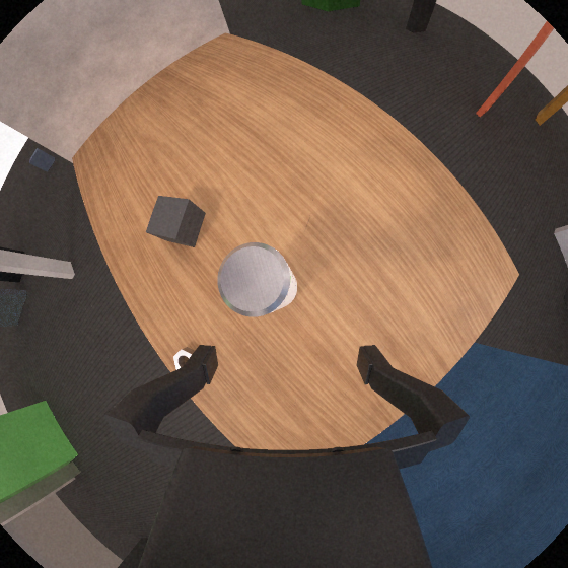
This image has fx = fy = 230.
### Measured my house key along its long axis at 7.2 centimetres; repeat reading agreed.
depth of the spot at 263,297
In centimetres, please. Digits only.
15.5

